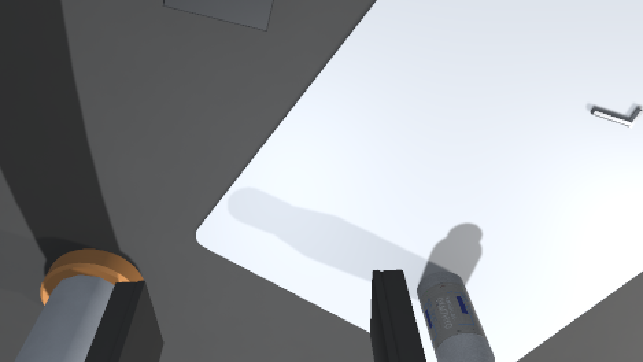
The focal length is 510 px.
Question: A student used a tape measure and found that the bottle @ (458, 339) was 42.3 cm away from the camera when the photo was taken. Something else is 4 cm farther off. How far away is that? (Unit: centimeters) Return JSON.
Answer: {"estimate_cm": 46.3}

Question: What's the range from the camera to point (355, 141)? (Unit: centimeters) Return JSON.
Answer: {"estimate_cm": 40.7}

